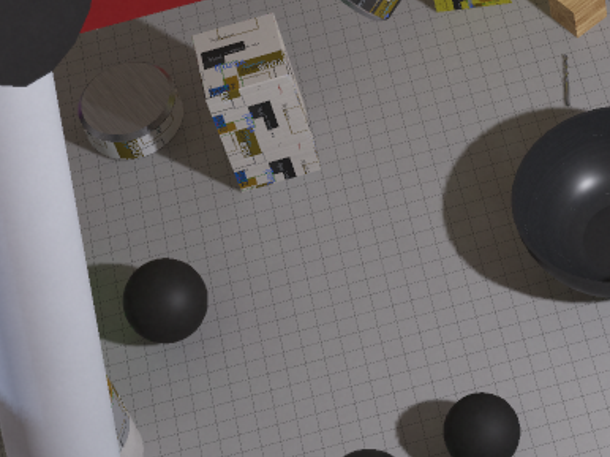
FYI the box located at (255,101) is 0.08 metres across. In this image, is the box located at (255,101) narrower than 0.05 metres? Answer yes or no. no
